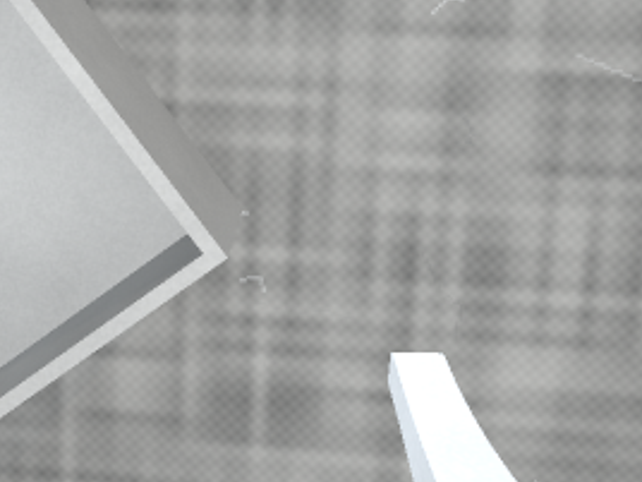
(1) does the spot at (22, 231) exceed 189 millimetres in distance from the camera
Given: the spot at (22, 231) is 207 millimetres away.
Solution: Yes.
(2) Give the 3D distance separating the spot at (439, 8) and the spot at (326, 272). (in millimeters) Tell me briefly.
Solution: It comes to 61 millimetres.
